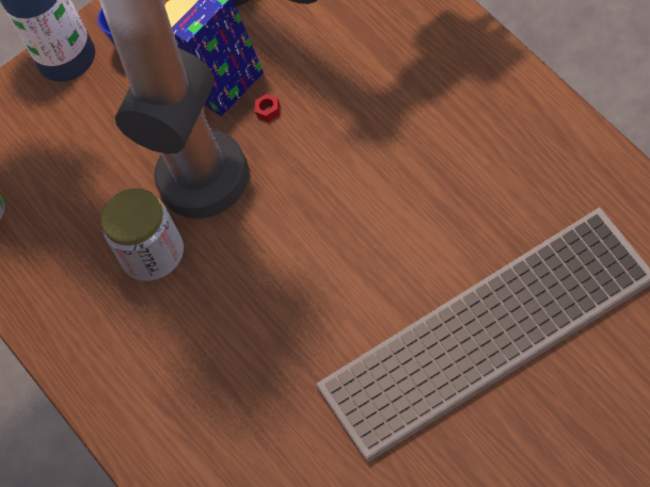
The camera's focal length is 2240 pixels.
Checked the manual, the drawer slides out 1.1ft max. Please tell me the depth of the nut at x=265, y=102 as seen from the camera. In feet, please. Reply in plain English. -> The nut at x=265, y=102 sits 10.2ft from the camera.
